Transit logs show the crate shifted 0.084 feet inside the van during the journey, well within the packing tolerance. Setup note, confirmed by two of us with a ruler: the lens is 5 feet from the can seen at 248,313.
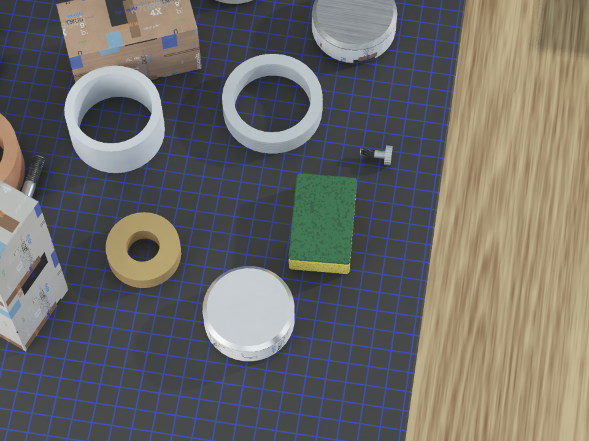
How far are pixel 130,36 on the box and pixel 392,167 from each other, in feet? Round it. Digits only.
1

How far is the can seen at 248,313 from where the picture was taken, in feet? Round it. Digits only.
5

